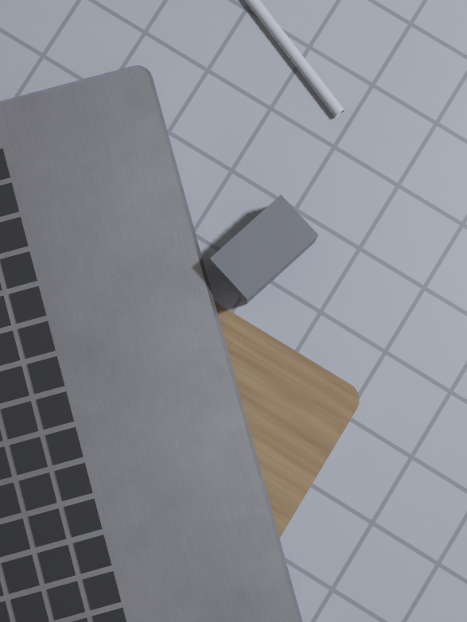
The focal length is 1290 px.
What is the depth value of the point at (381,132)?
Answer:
around 69.6 centimetres
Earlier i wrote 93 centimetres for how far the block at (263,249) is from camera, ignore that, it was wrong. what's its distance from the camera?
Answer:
around 66.3 centimetres
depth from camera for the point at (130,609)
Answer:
around 65.9 centimetres
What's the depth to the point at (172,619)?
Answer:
around 65.9 centimetres
